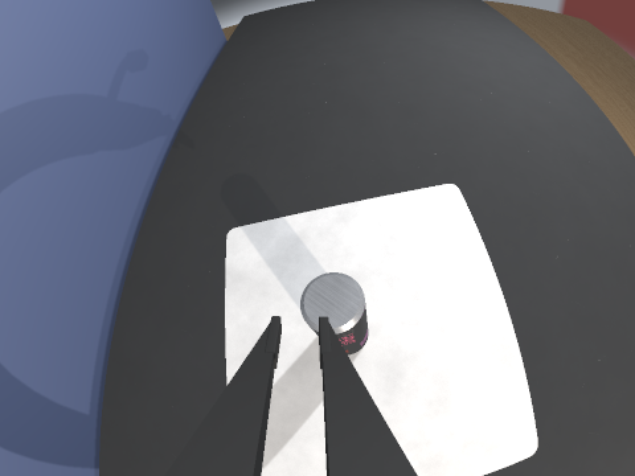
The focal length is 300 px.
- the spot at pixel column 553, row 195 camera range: 0.382m
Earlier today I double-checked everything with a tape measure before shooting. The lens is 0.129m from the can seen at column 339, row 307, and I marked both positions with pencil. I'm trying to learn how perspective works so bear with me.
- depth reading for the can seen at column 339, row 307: 0.129m
